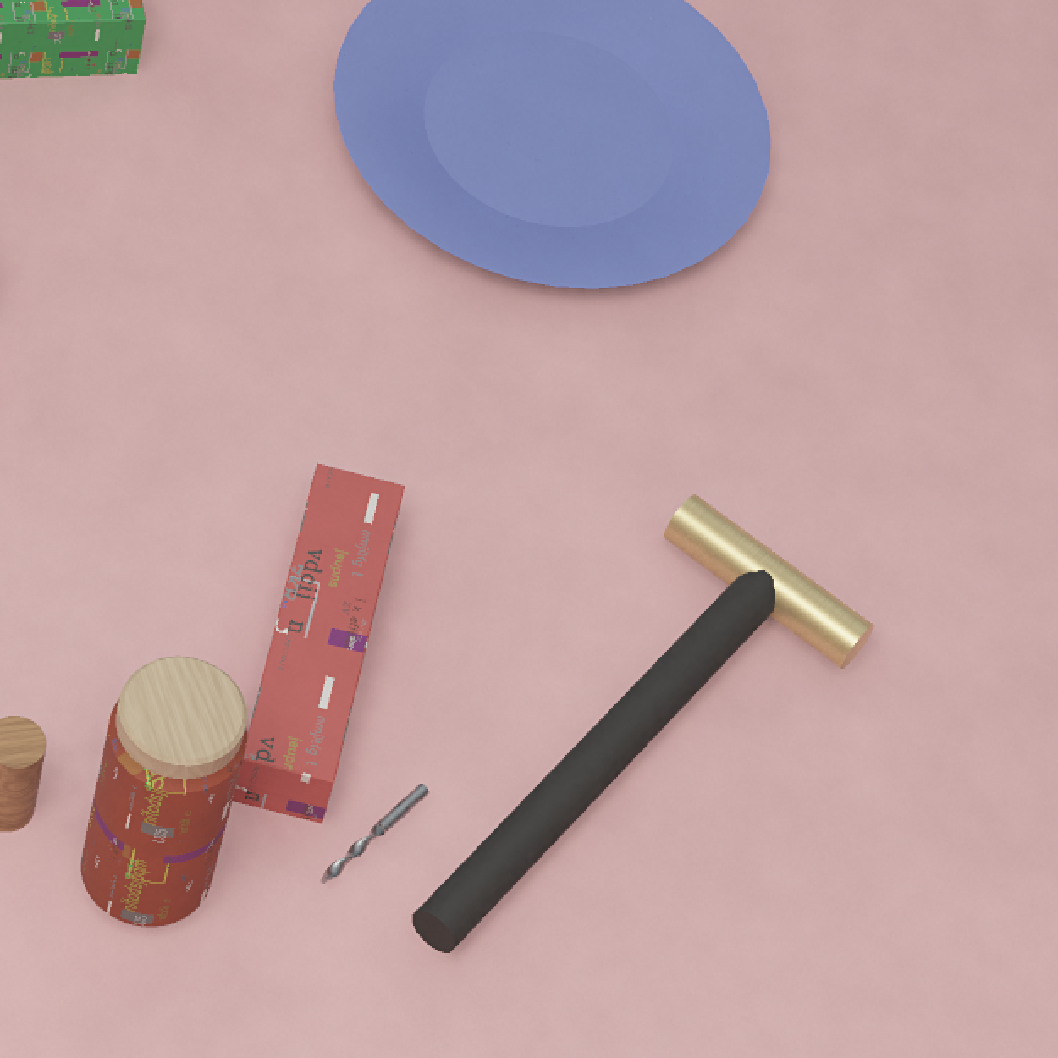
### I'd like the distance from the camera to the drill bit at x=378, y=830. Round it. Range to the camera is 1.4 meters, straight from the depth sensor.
The camera depth at the drill bit at x=378, y=830 is 1.4 meters.

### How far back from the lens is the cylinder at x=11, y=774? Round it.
Along the camera's viewing axis, the cylinder at x=11, y=774 is 1.3 meters out.

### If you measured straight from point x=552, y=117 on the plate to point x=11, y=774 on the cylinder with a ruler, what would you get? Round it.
Going straight from point x=552, y=117 on the plate to point x=11, y=774 on the cylinder covers 0.4 meters.

